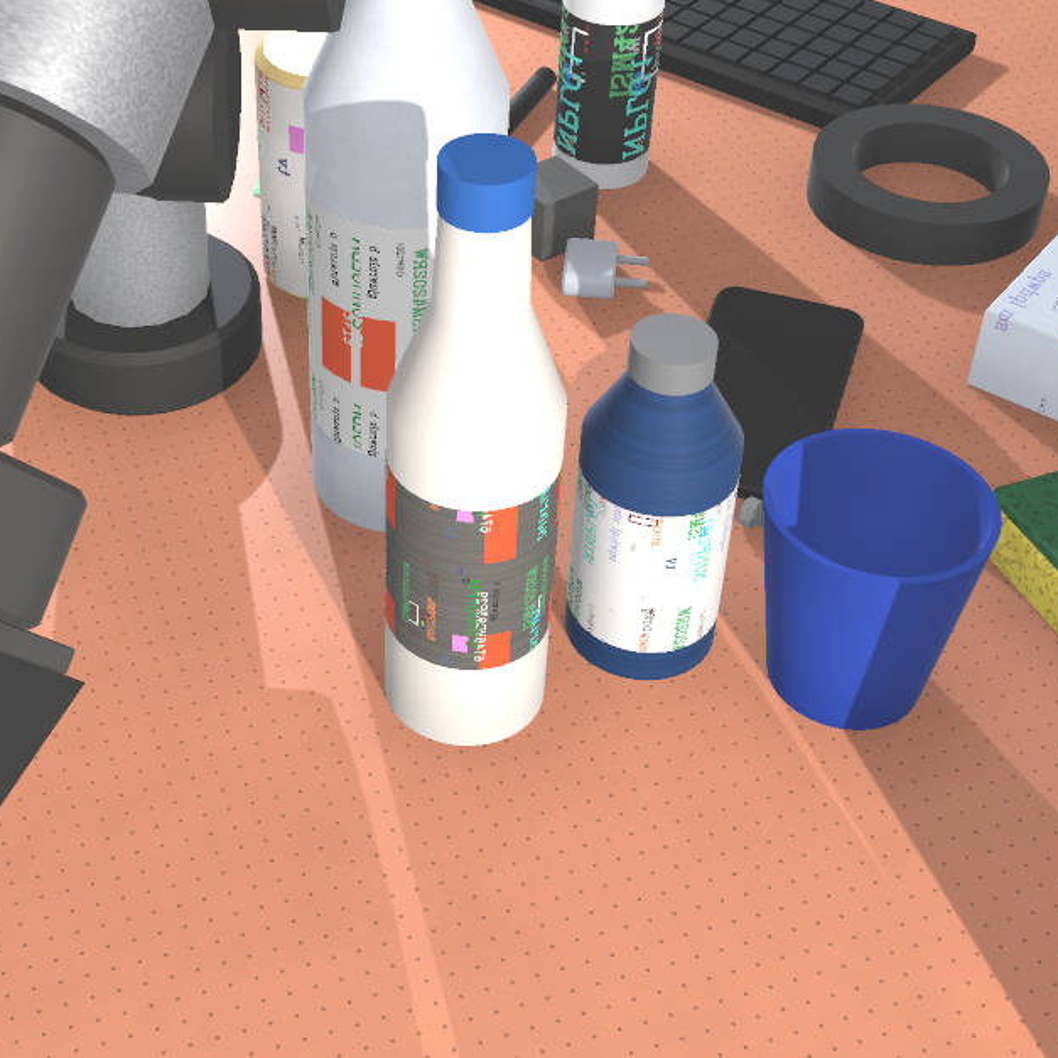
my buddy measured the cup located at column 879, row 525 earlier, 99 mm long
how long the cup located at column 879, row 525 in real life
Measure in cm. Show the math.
Actual size = 9.9 cm (your figure)
No estimate is needed, so the answer is 9.9 cm.
